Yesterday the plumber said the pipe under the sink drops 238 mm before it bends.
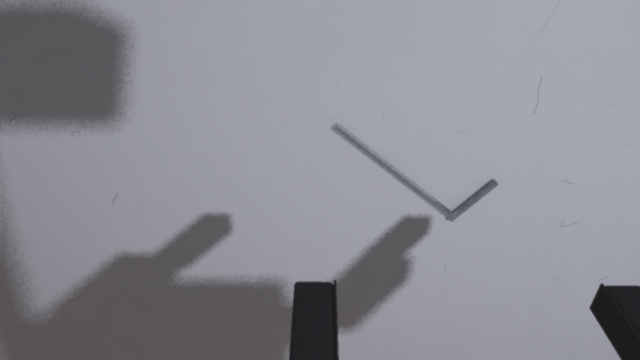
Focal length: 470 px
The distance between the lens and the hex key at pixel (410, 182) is 210 mm.
